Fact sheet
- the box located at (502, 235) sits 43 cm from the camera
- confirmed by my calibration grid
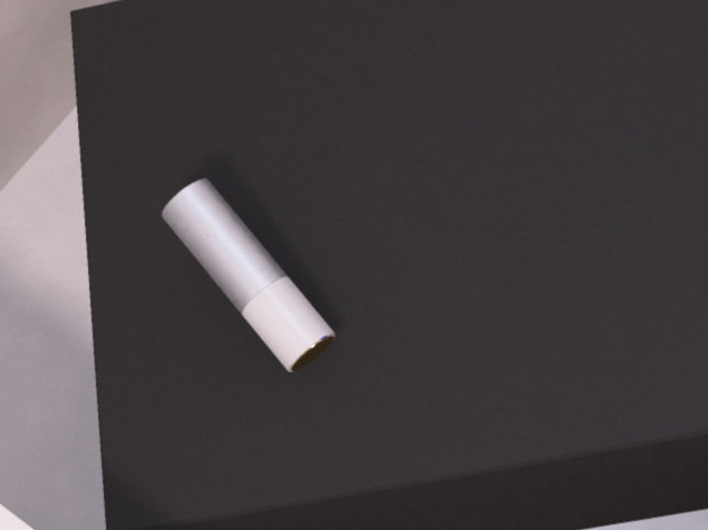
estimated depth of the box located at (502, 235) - 43 cm
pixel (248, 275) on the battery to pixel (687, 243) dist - 8.4 cm
